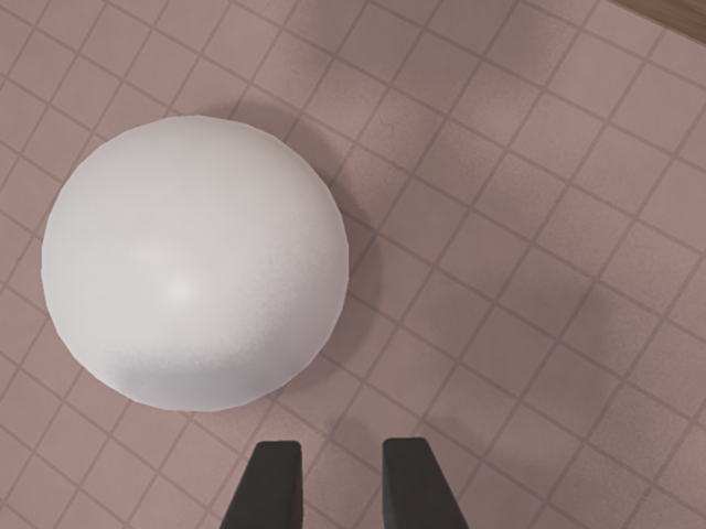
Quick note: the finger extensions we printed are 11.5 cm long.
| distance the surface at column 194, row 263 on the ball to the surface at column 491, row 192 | 8.8 cm |
